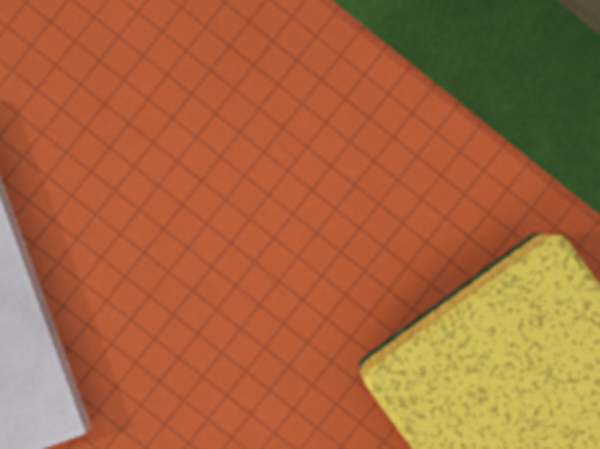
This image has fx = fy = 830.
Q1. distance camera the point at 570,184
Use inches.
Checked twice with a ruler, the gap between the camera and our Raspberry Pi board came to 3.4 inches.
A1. 34.8 inches.

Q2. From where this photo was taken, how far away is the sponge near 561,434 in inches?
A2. 9.6 inches.

